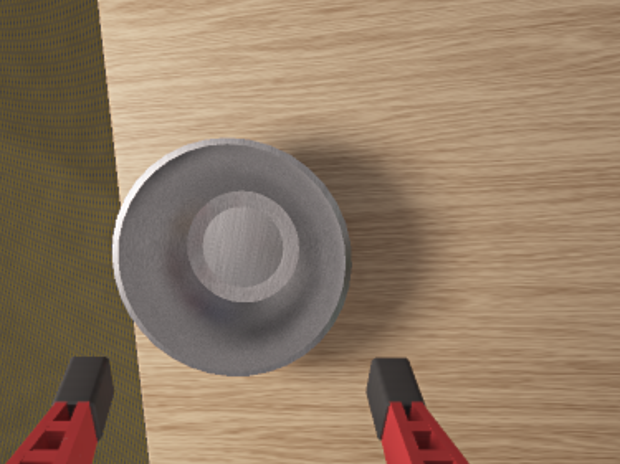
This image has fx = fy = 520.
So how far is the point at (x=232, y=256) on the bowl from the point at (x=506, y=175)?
155 mm
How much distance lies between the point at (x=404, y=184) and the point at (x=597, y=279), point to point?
115 mm
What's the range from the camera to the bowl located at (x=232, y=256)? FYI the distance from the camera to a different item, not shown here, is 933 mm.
300 mm
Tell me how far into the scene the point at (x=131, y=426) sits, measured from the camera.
1320 mm
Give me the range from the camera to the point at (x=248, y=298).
302 mm
